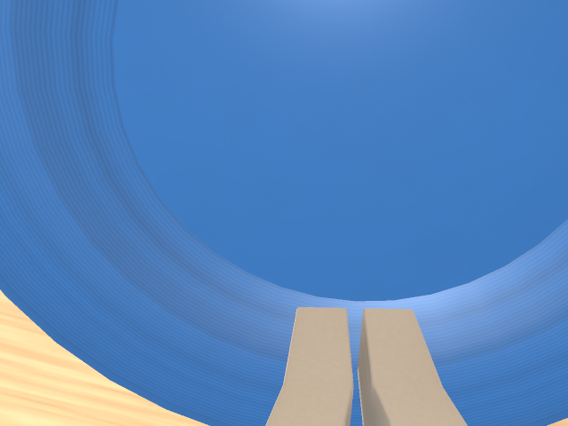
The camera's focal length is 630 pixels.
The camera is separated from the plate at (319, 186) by 18 centimetres.
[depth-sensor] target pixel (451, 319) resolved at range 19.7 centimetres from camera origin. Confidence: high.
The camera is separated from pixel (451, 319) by 19.7 centimetres.
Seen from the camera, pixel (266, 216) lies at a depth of 18.6 centimetres.
